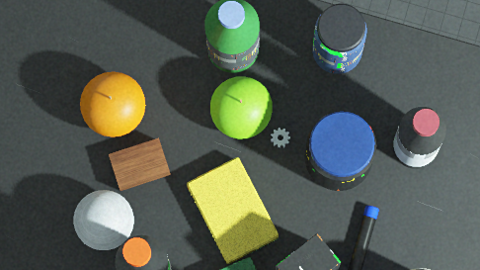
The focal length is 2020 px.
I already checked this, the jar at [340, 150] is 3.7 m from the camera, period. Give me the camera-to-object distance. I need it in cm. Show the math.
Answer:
Distance: about 370.0 cm (from the question)
No estimate is needed, so the answer is 370.0 cm.
